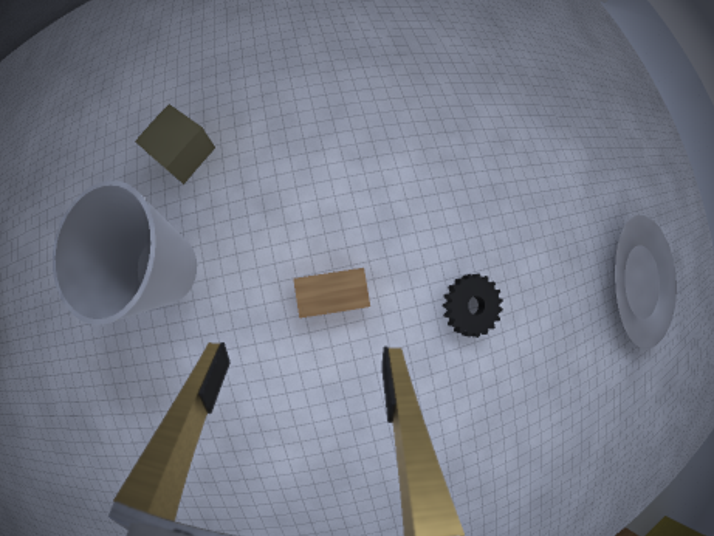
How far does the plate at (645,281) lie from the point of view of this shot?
26.1 centimetres

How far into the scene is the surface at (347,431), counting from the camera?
21.7 centimetres

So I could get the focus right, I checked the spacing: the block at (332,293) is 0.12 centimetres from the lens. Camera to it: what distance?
It looks closer to 21.3 centimetres, so I'd double-check that 0.12 centimetres.

